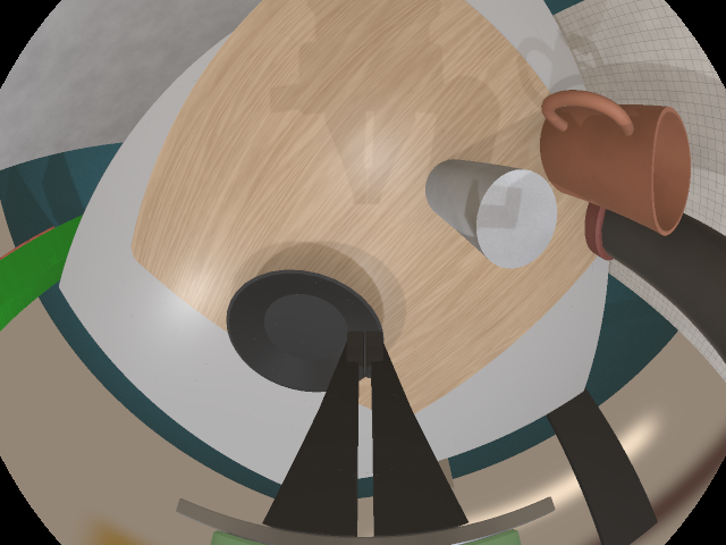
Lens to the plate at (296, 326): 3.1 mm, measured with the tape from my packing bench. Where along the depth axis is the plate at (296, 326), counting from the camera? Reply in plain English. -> Roughly 225 mm. The 3.1 mm figure must have the wrong number or unit.
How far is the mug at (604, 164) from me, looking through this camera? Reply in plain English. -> 96 mm or so.
